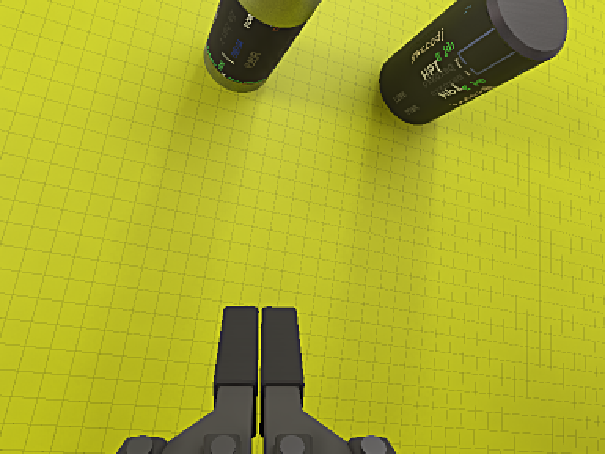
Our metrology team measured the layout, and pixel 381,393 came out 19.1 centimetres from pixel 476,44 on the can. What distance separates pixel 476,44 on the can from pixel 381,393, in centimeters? 19.1 centimetres.
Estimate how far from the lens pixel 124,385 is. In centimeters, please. 19.7 centimetres.
